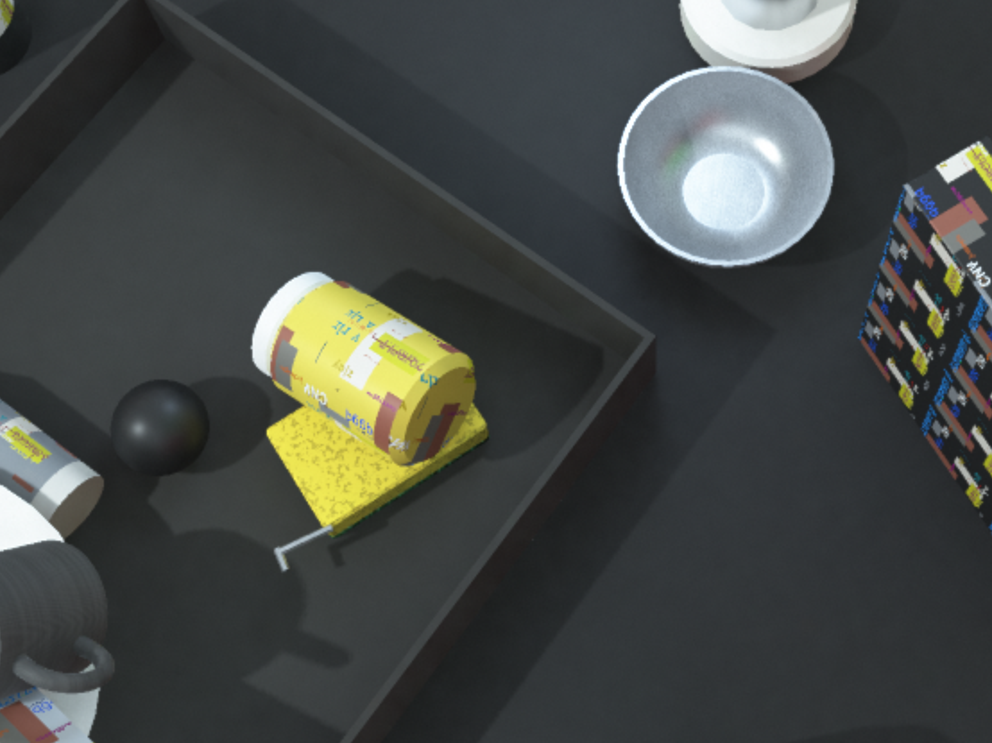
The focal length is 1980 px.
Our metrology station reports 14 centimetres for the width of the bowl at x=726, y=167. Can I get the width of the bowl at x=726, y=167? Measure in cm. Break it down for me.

Actual size = 14.0 cm (from the question)
So the width is 14.0 cm.
